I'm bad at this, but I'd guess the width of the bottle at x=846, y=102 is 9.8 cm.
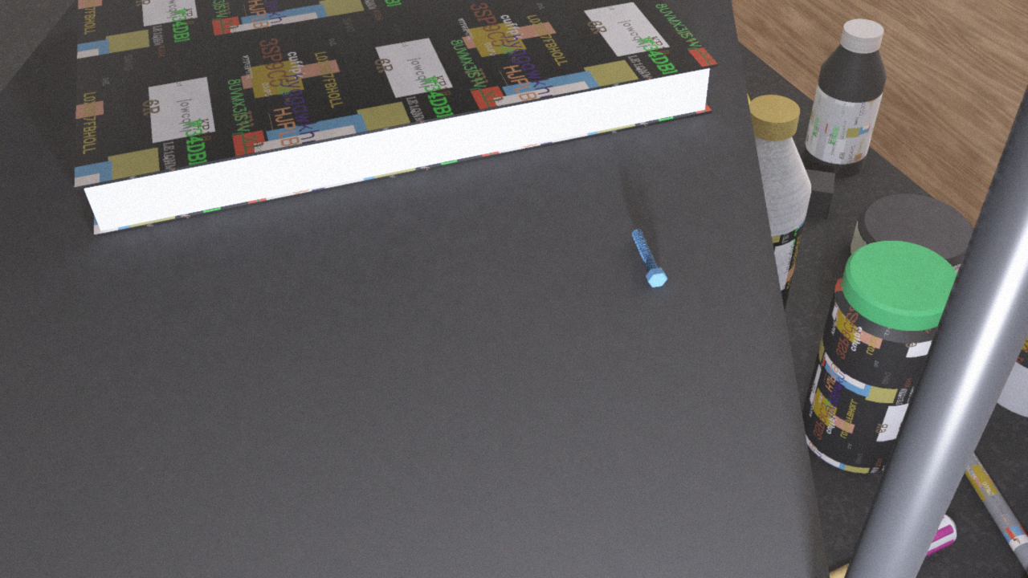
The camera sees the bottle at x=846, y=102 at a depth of 80.3 cm.
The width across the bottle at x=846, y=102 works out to 5.1 cm.
